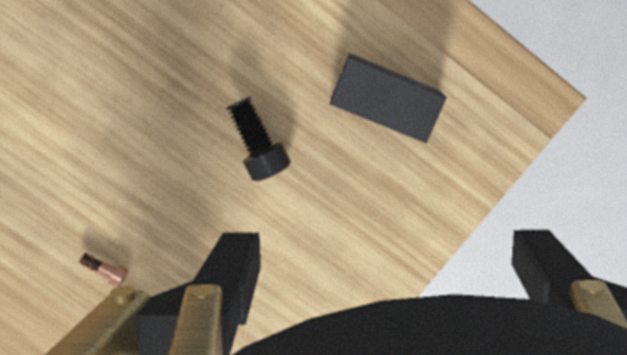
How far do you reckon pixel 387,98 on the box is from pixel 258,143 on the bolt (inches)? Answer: Approximately 4 in.
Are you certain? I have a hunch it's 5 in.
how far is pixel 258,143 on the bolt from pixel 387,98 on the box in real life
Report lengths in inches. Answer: Approximately 4 in.
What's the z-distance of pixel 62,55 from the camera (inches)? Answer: Approximately 19 in.
